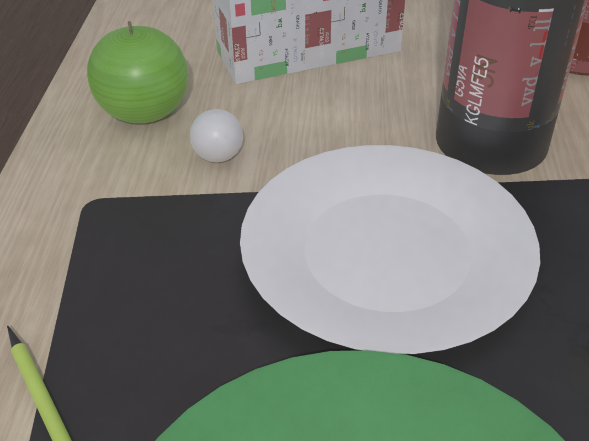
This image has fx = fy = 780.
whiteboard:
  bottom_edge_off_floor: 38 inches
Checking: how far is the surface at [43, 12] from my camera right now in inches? 83.9 inches
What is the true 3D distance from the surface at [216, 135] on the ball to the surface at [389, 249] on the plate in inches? 6 inches
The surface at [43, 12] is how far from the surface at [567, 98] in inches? 70.5 inches
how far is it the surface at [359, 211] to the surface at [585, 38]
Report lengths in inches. 10.6 inches
